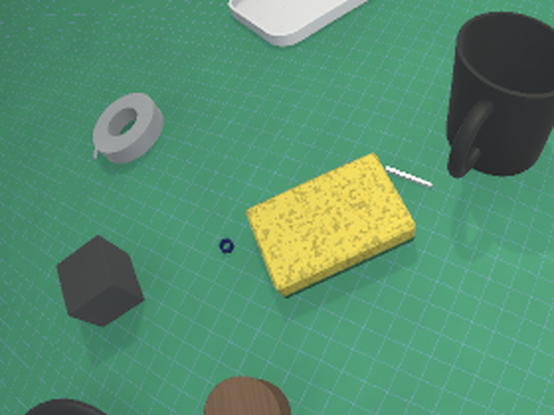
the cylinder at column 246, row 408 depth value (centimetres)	23.4
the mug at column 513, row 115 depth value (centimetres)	22.5
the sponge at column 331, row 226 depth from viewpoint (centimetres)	27.6
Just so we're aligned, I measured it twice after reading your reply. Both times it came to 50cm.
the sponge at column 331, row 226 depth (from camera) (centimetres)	50
